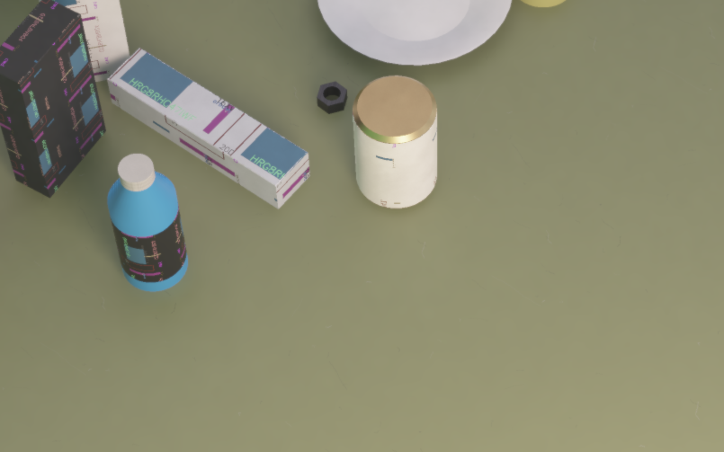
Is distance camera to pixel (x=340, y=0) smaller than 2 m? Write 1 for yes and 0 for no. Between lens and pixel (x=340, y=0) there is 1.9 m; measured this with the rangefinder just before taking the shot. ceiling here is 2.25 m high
1
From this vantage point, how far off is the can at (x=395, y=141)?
1.71 m.
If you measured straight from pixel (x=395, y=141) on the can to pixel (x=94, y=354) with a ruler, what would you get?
I get 0.3 m.
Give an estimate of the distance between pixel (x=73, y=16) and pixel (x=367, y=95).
Straight line: 0.24 m.
